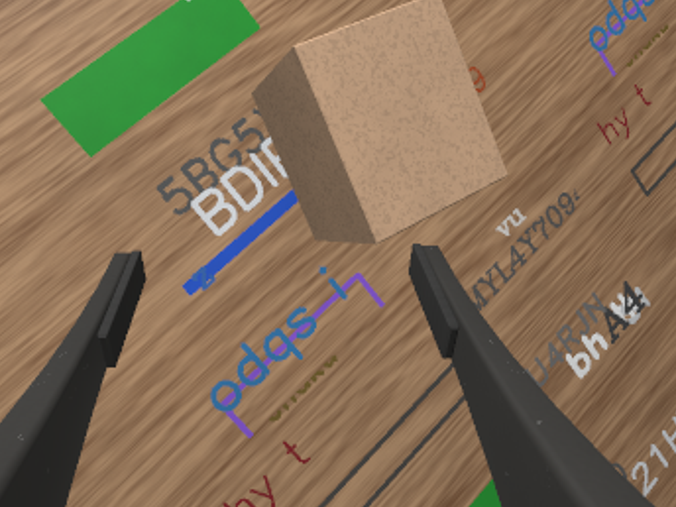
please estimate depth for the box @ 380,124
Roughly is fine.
24 cm

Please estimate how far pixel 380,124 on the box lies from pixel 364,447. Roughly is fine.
21 cm

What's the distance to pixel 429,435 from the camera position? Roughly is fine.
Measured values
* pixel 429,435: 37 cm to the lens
37 cm

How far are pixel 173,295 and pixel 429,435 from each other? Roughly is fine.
20 cm

